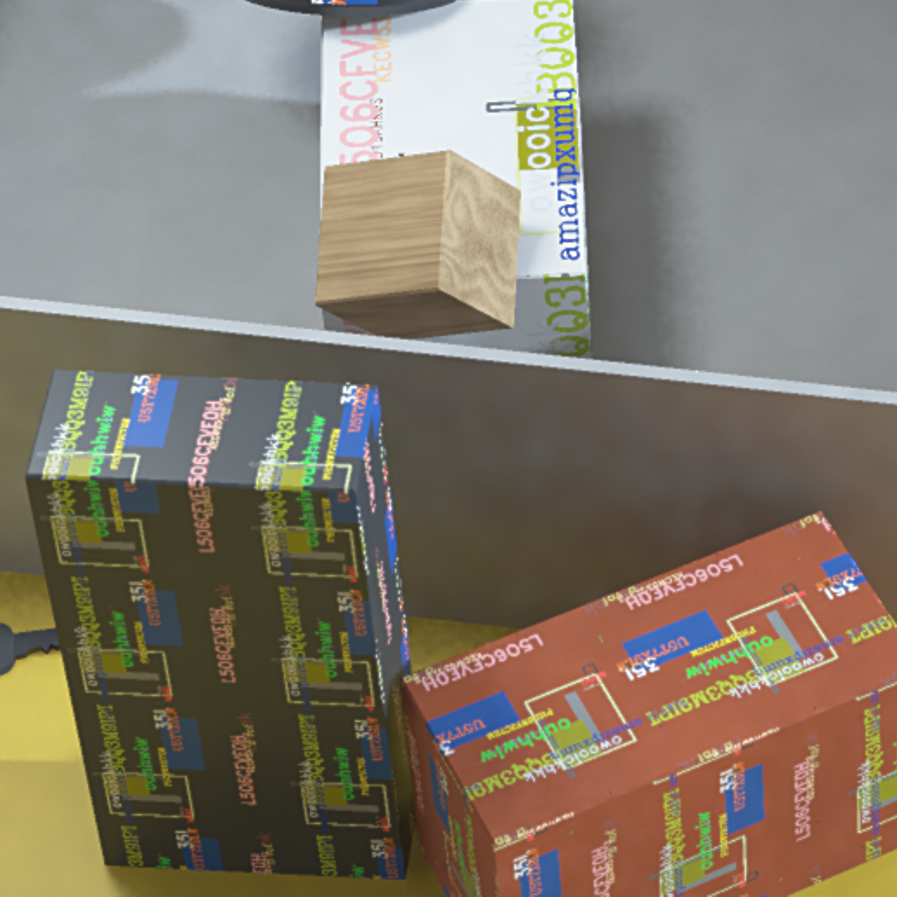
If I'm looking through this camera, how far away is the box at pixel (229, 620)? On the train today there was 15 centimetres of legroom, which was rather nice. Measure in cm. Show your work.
Real size ≈ 9.2 cm
Edges: (58, 644), (402, 603)
Size in the image = √((402 - 58)² + (644 - 603)²) = 346 px
Focal length ≈ 4630 px
Distance from the camera = focal length × real size / size in the image = 4630 × 9.2 / 346 = 123.1 cm
